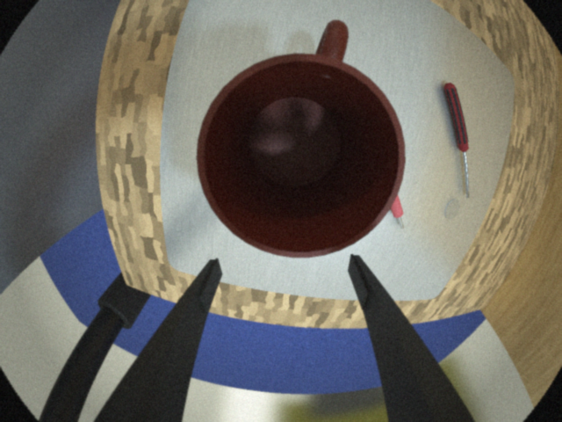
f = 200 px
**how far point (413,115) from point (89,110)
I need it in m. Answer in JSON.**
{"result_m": 0.635}

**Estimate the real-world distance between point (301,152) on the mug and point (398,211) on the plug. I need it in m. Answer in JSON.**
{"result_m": 0.103}

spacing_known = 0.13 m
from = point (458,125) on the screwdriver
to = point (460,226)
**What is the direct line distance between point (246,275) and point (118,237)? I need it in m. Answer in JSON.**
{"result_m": 0.182}

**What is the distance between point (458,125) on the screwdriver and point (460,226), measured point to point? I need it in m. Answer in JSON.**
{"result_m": 0.13}

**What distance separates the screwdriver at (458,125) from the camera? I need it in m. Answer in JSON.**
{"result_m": 0.125}

